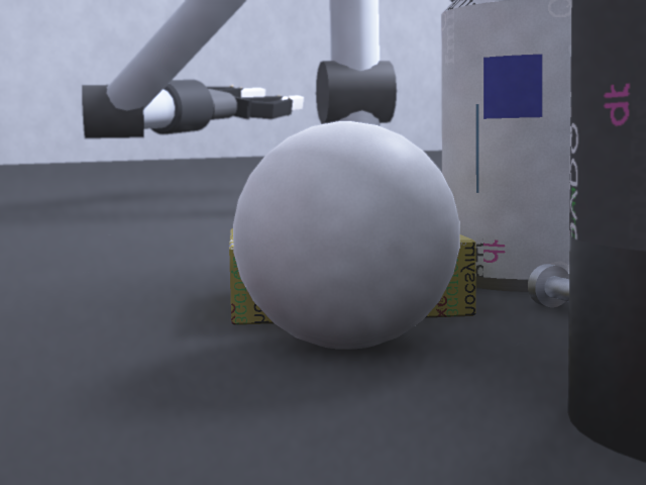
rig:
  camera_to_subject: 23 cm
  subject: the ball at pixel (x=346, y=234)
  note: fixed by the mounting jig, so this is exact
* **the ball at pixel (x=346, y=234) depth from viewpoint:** 23 cm
